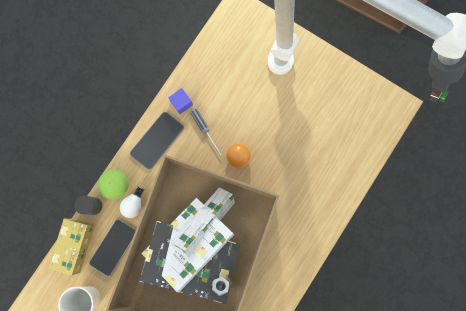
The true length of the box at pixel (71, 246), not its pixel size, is 0.13 metres.
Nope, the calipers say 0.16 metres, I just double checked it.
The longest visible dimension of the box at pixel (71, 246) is 0.16 metres.
